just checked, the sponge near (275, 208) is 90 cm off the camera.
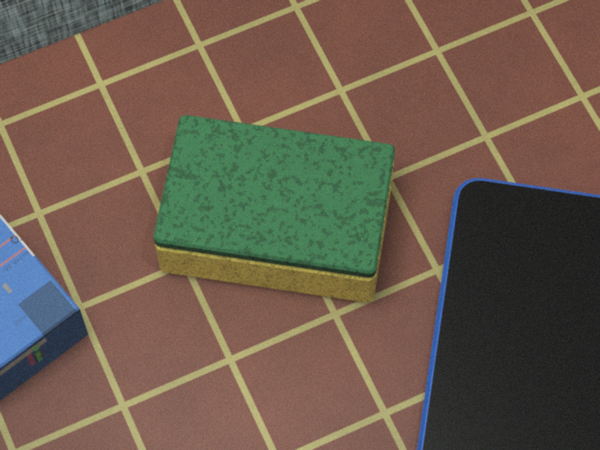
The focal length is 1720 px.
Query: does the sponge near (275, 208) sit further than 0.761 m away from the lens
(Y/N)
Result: Y
